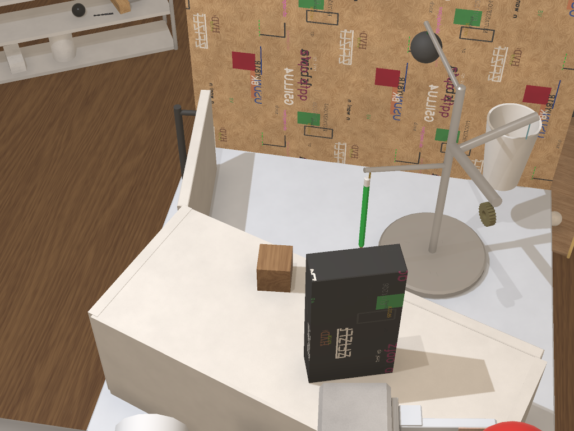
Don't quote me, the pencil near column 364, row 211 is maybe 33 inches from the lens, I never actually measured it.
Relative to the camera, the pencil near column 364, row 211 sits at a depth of 46.1 inches.
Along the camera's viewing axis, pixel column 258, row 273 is 40.3 inches out.
